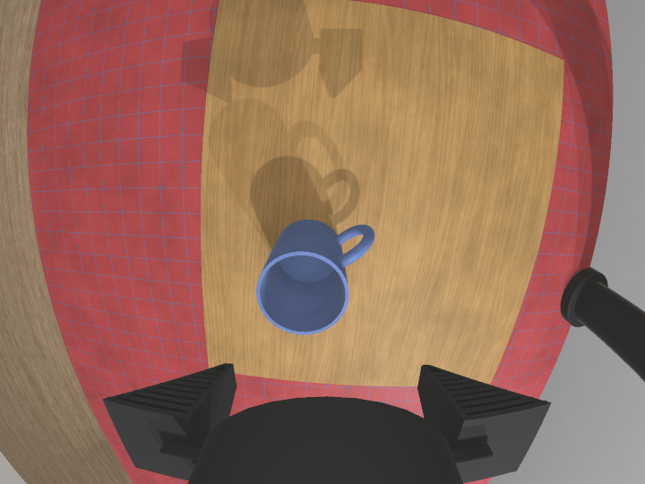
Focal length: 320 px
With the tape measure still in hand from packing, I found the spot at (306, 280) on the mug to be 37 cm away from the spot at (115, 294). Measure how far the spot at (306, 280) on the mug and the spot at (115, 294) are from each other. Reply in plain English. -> 37 cm
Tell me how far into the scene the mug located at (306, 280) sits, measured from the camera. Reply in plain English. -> It's 49.7 cm away.
